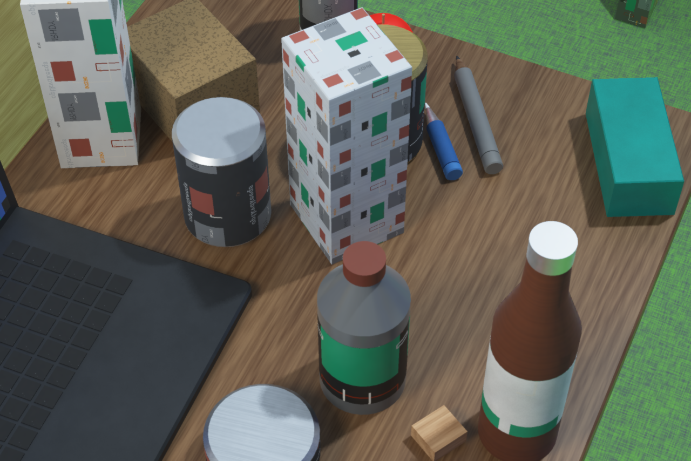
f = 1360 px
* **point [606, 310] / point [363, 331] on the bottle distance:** 24.4 centimeters
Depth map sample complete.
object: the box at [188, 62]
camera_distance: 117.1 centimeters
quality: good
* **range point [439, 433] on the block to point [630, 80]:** 38.3 centimeters
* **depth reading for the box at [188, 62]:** 117.1 centimeters
